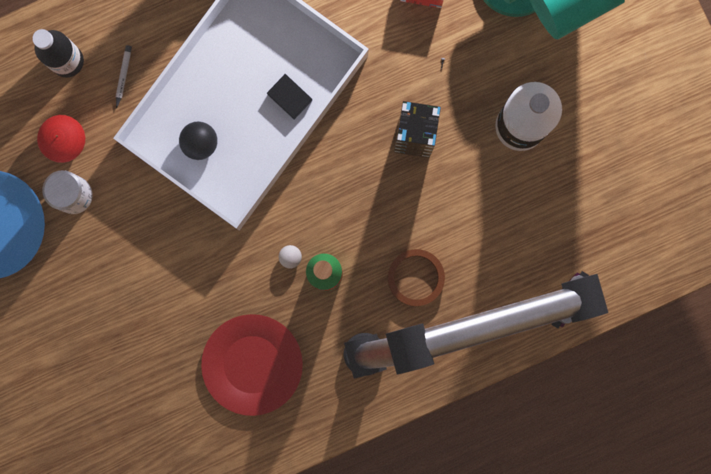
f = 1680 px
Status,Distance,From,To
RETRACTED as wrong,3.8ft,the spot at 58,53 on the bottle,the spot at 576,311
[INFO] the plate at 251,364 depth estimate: 9.5ft
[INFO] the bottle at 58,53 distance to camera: 9.1ft
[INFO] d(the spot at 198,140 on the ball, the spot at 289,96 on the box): 0.6ft
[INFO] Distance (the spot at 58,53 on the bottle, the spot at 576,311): 3.2ft
